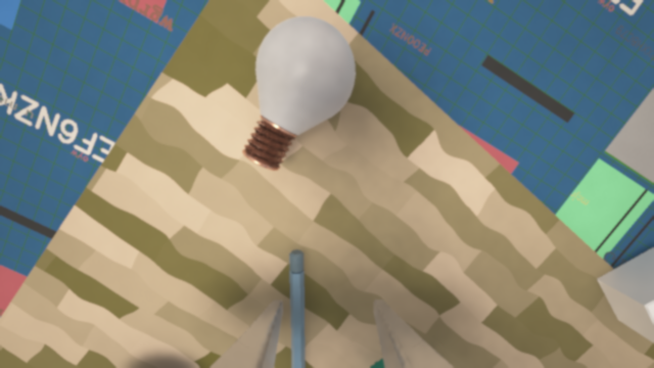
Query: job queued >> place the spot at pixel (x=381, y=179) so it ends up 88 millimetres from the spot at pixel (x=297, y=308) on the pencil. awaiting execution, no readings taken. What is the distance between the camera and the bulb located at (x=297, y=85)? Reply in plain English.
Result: Roughly 88 millimetres from the viewpoint.
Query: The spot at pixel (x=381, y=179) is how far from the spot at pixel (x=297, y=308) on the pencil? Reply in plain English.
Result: They're about 79 millimetres apart.
